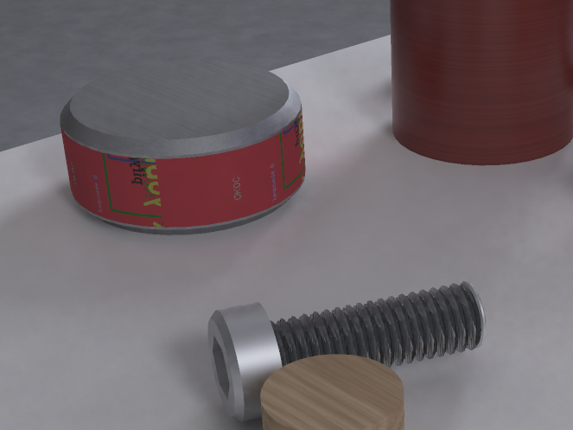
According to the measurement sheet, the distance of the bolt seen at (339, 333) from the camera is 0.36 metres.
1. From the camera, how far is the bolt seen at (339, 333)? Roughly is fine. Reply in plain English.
Depth: 0.36 metres.
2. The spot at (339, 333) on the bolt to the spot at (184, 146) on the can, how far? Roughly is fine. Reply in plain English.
I get 0.12 metres.
